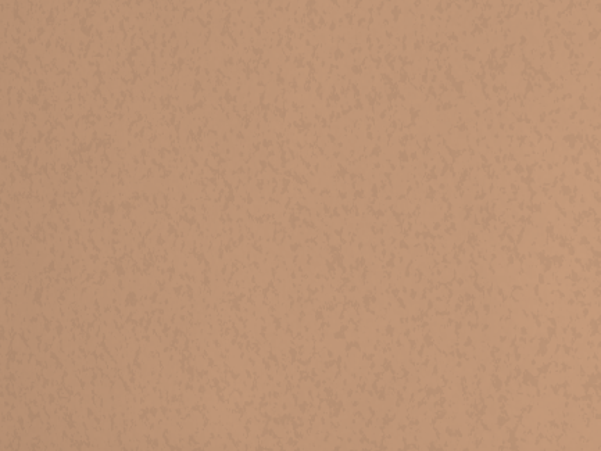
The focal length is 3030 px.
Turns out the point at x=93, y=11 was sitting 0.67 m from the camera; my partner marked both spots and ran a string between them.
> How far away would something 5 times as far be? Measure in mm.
3350 mm.
